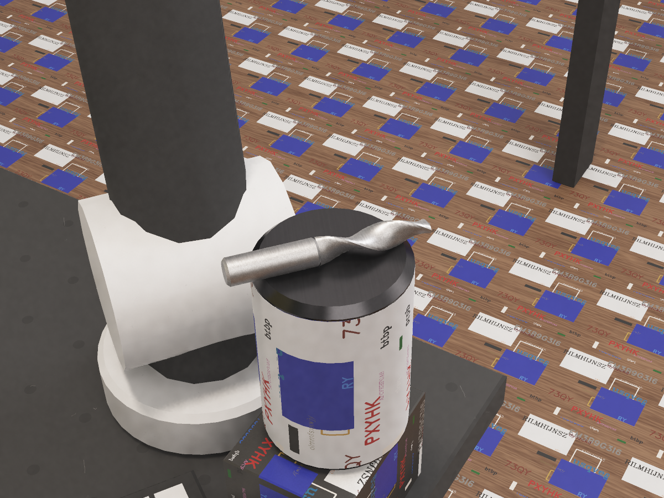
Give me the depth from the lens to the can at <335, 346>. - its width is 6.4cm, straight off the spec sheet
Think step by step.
True span ≈ 6.4 cm (your figure)
Edge pixels: (258, 365), (411, 351)
Span in the image = √((411 − 258)² + (365 − 351)²) = 154 px
Focal length ≈ 1070 px
Depth = focal length × true span ÷ span in the image = 1070 × 6.4 ÷ 154 = 44.5 cm
